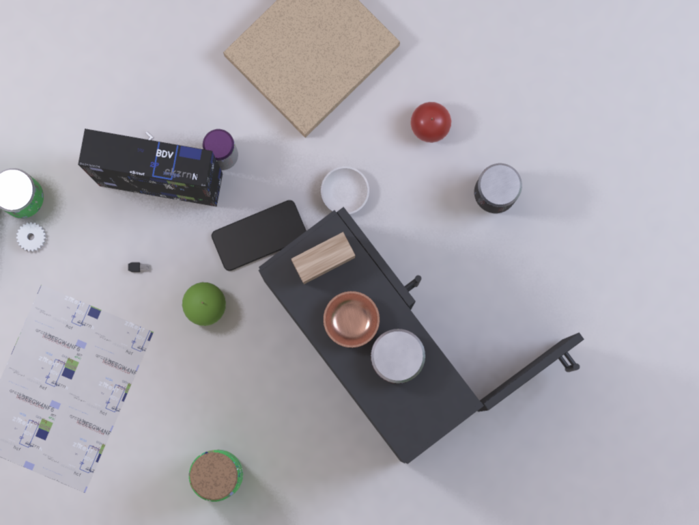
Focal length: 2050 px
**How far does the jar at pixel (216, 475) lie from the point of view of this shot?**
About 3.3 meters from the camera.

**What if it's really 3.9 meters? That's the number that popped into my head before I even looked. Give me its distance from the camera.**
It's roughly 3.3 meters from the lens.

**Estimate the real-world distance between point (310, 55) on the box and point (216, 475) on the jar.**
Approximately 0.7 meters.

